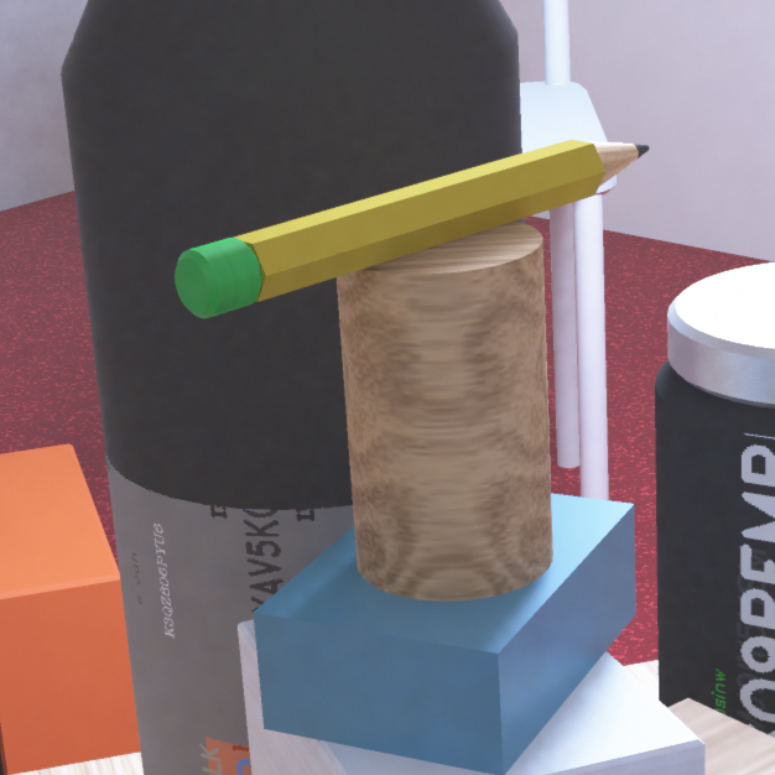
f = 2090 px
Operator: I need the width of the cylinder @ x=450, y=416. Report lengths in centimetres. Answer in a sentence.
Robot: The physical width of the cylinder @ x=450, y=416 comes out to 3.1 centimetres.
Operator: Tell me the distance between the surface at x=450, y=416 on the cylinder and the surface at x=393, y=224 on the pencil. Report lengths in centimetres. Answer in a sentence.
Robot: From the surface at x=450, y=416 on the cylinder to the surface at x=393, y=224 on the pencil it is 3 centimetres.
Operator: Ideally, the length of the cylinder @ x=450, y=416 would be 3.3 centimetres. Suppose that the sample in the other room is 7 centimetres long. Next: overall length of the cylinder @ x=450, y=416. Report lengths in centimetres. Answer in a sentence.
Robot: The longest visible dimension of the cylinder @ x=450, y=416 is 5.5 centimetres.
